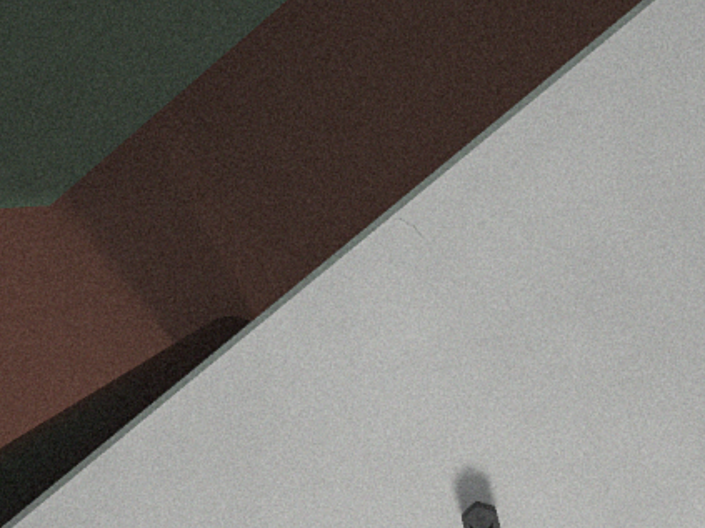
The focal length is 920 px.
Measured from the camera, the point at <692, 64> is 235 millimetres away.
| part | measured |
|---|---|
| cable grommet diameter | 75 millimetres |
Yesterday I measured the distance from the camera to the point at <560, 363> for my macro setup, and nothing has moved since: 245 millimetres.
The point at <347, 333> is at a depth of 250 millimetres.
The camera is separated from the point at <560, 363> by 245 millimetres.
